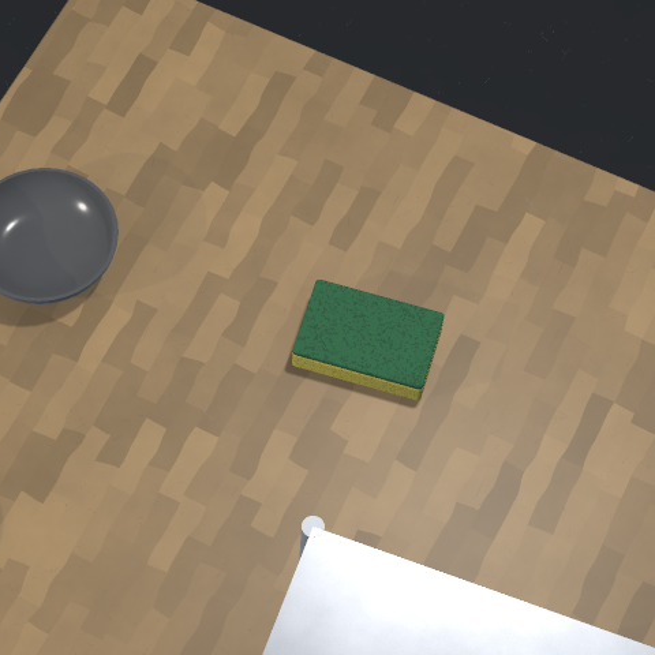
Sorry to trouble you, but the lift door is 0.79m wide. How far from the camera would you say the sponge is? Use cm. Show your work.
Physical size ≈ 7.6 cm
Edge pixels: (355, 383), (379, 296)
Size in the image = √((379 - 355)² + (383 - 296)²) = 90 px
Focal length ≈ 2100 px
Distance from the camera = focal length × physical size / size in the image = 2100 × 7.6 / 90 = 177.3 cm
